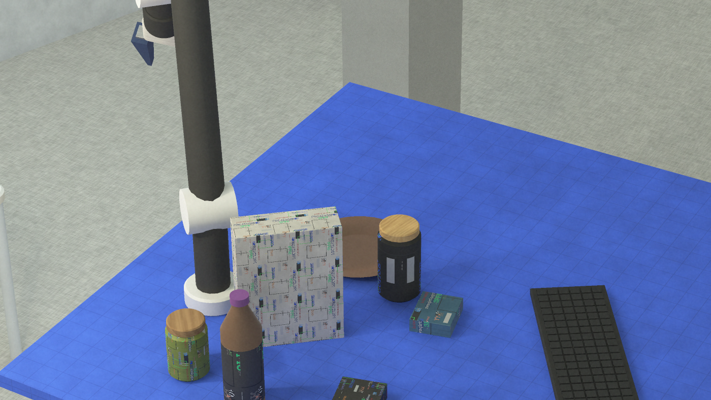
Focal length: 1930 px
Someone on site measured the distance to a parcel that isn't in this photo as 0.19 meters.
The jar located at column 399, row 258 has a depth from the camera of 3.3 meters.
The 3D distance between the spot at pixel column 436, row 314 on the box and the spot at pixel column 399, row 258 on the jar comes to 0.1 meters.
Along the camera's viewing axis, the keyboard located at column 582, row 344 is 3.2 meters out.
